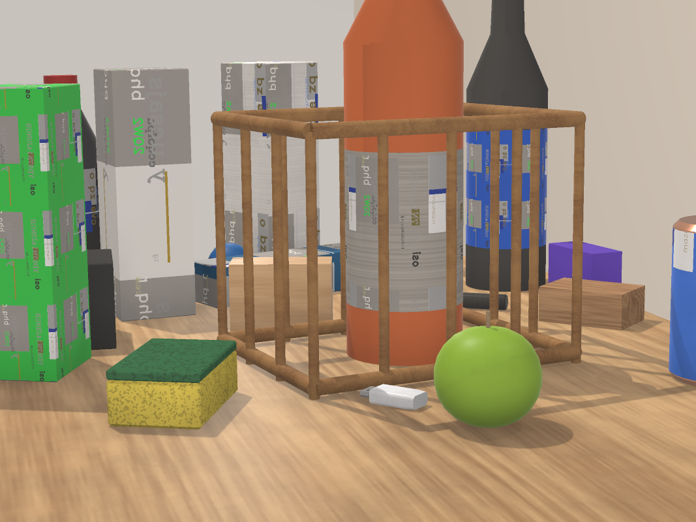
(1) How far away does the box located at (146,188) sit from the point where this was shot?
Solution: 114.3 centimeters
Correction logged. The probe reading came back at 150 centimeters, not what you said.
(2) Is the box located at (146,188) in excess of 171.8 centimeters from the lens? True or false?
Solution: false
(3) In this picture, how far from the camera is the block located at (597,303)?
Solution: 145.1 centimeters
